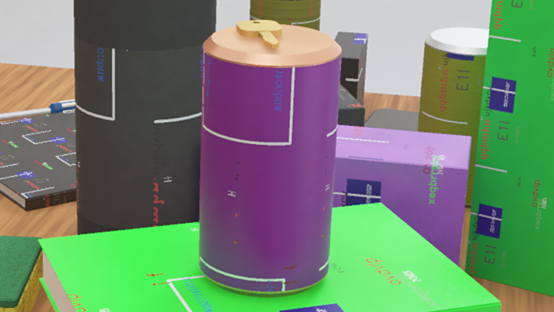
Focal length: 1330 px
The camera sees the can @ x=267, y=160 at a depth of 61.9 cm.
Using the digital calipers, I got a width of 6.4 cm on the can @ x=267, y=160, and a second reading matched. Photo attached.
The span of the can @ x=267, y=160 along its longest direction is 12.1 cm.
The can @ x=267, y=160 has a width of 6.4 cm.
